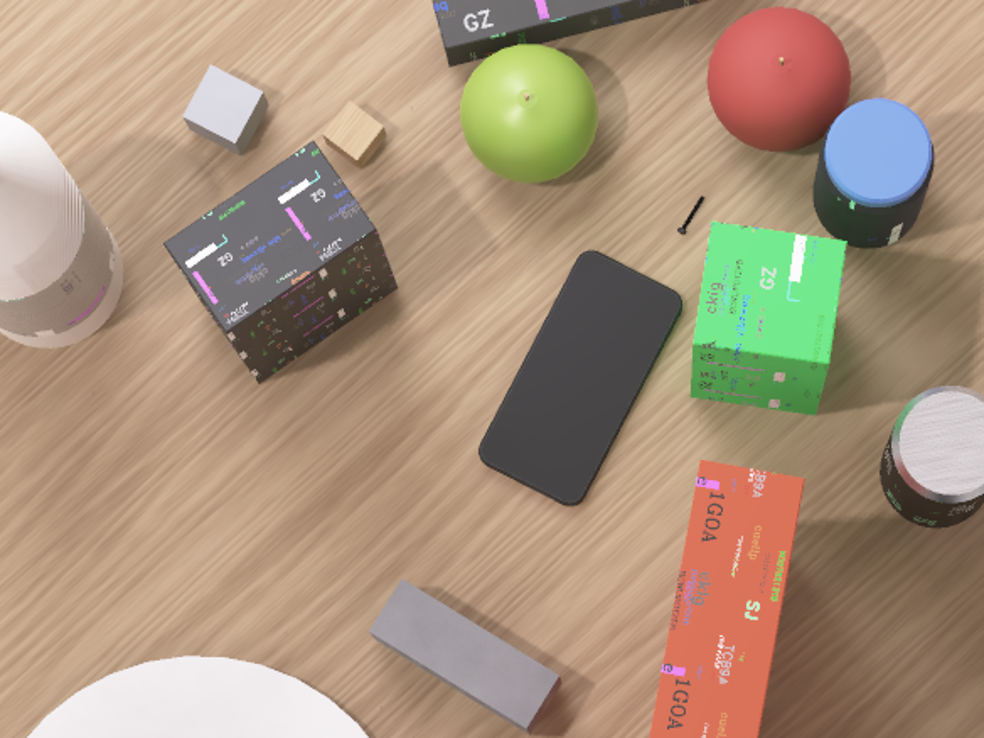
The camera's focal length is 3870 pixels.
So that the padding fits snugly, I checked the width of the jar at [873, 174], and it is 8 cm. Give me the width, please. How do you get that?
True size = 8.0 cm (from the question)
There's nothing to calculate: the width is 8.0 cm.
